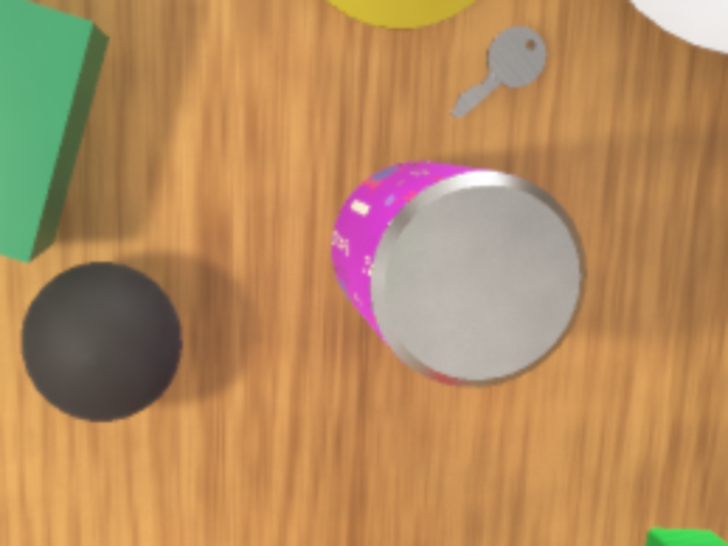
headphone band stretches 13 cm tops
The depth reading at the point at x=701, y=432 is 47.2 cm.
